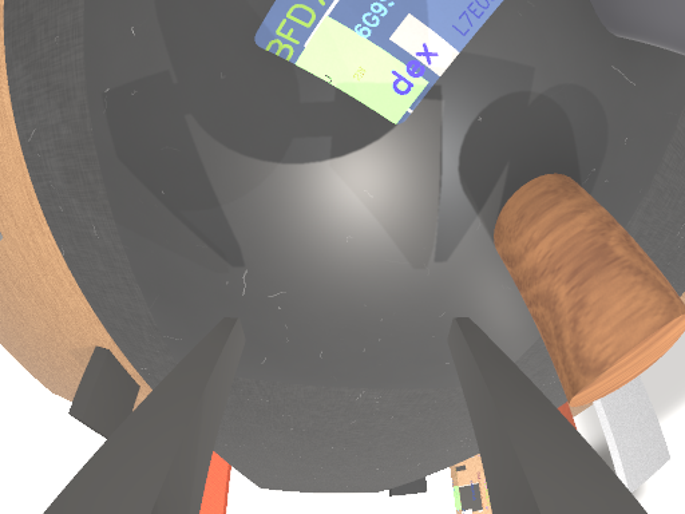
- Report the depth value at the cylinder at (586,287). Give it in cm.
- 6.5 centimeters
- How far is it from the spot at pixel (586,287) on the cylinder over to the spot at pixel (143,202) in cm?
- 16.1 centimeters
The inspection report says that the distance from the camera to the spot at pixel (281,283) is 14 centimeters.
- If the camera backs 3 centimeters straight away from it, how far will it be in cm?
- 17 centimeters
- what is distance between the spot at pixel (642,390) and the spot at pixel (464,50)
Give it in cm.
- 194.3 centimeters
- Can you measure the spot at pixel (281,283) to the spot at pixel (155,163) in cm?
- 7.8 centimeters
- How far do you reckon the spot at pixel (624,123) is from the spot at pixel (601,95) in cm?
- 2.2 centimeters
